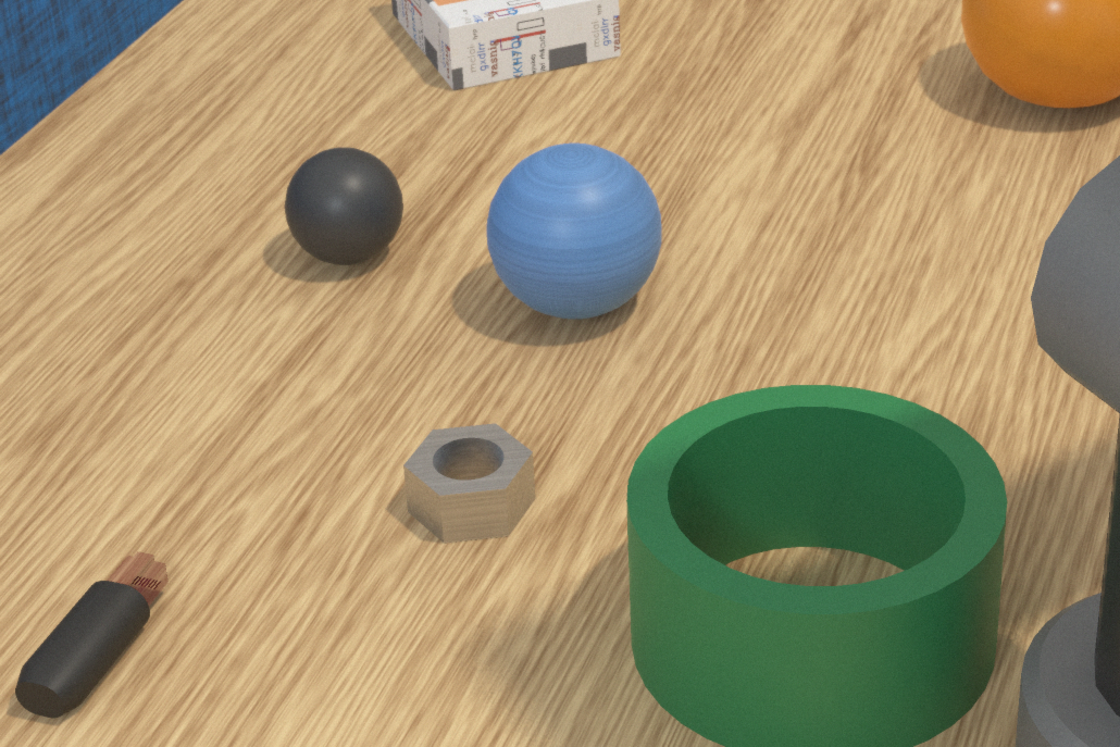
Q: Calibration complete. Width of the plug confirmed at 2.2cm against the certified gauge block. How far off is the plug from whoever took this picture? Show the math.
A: Actual span: about 2.2 cm (given)
Edge pixels: (67, 614), (119, 655)
Apparent span = sqrt((119 - 67)^2 + (655 - 614)^2) = 66 px
Focal length: about 2280 px
Distance from the camera = focal length * actual span / apparent span = 2280 * 2.2 / 66 = 76.0 cm
